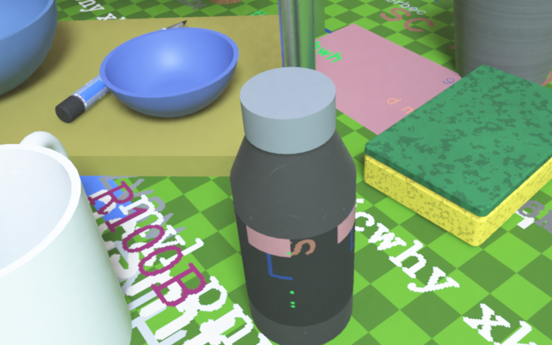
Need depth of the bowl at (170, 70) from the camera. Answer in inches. 14.5
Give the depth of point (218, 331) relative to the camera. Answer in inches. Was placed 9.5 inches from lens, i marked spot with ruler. 9.5
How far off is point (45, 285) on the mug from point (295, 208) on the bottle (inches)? 3.2
